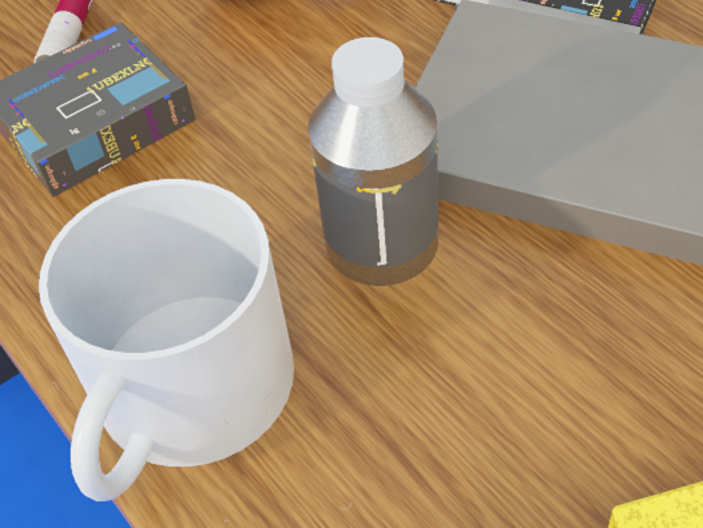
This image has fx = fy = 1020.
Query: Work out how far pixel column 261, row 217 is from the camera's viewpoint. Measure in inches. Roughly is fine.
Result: 21 inches.
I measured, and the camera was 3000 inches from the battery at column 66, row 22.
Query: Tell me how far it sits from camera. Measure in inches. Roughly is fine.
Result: I think there's been a mix-up: it looks like 24 inches, not 3000 inches.
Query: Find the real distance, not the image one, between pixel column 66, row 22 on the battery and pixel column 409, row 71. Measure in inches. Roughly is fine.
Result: 8 inches.
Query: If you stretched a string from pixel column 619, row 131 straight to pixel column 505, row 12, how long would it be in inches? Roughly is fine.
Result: 4 inches.
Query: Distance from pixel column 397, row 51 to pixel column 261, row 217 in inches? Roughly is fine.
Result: 6 inches.
